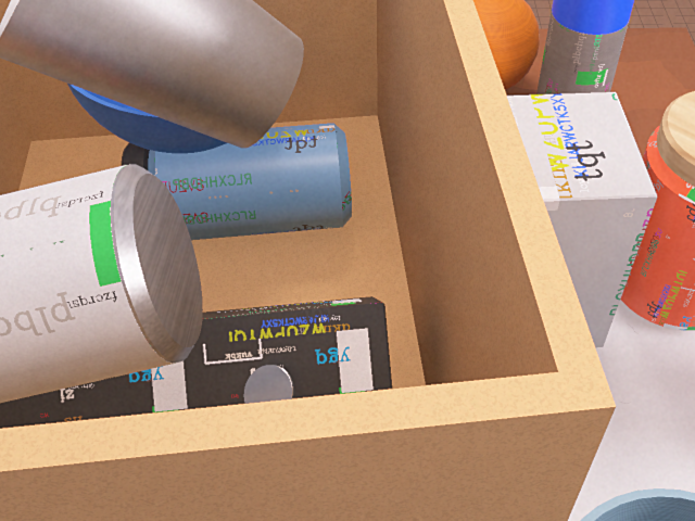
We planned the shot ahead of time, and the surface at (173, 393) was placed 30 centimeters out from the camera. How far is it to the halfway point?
That comes to 15 centimeters.
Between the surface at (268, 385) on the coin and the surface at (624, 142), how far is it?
It comes to 17.8 centimeters.
